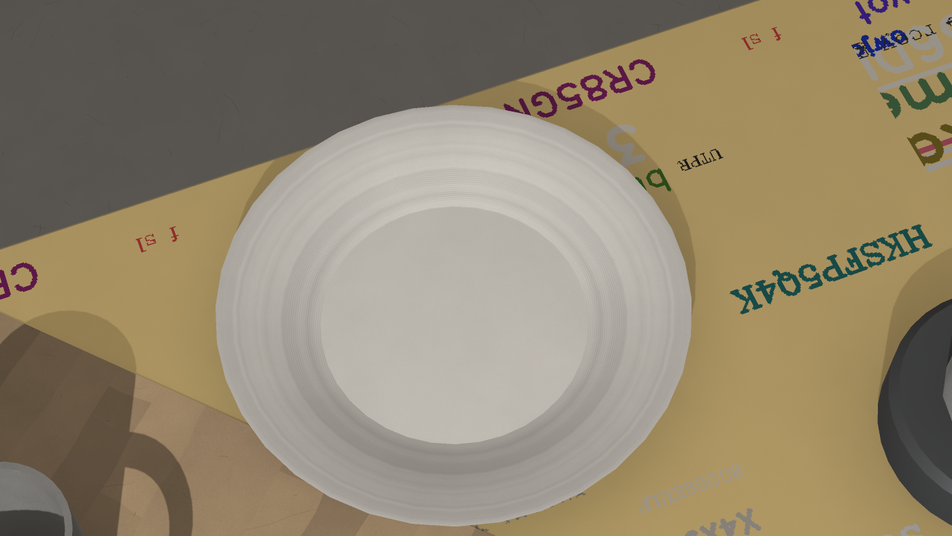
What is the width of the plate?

21.8 cm

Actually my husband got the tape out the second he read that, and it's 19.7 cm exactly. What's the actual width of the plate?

19.7 cm

